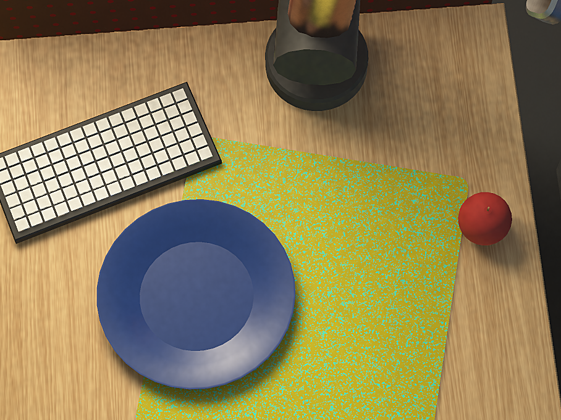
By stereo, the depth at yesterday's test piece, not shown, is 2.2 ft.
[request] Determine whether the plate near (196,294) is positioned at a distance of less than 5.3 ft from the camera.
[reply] Nope
